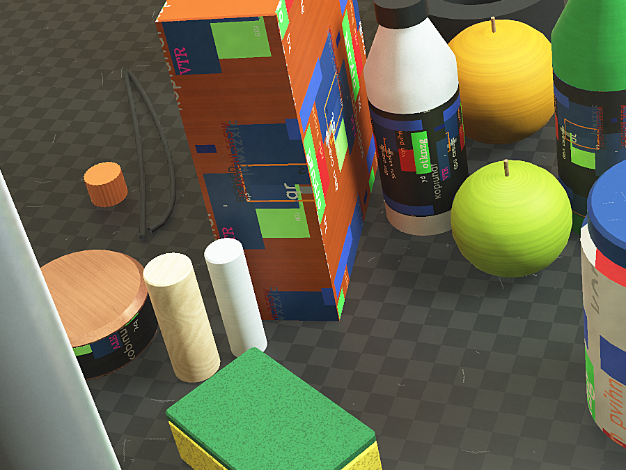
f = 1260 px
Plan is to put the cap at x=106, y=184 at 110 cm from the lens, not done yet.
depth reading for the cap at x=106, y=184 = 84.9 cm
